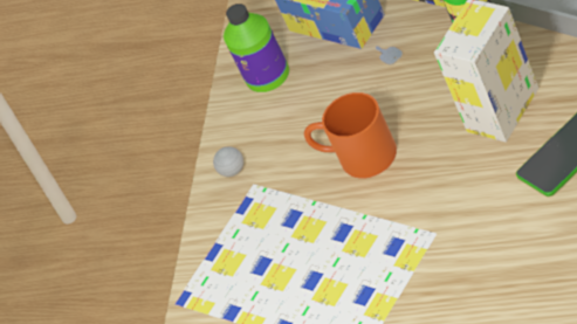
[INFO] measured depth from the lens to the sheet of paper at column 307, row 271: 3.28 meters
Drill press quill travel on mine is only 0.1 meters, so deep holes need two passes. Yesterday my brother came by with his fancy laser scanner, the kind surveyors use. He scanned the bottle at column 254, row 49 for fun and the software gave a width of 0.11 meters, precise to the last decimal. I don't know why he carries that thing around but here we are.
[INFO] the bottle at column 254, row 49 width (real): 0.11 meters
